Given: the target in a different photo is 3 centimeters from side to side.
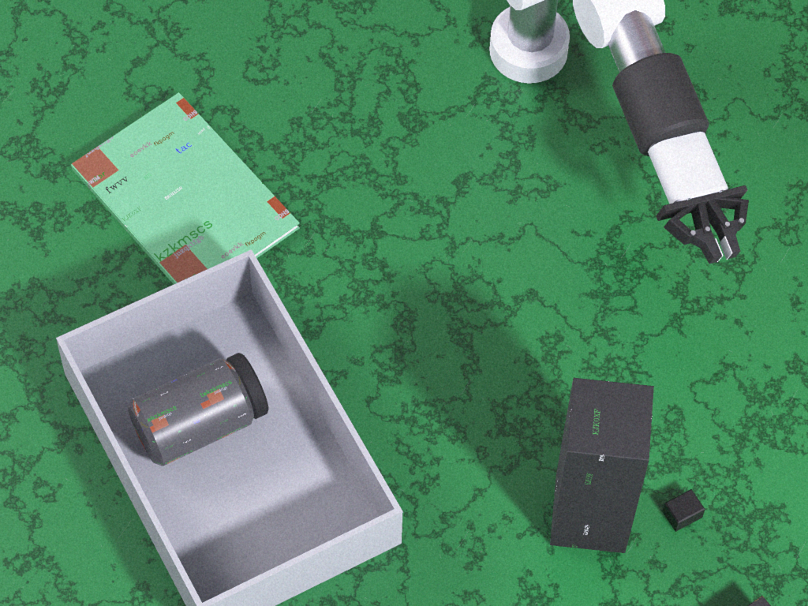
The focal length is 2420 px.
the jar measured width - 7 centimeters
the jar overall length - 12 centimeters
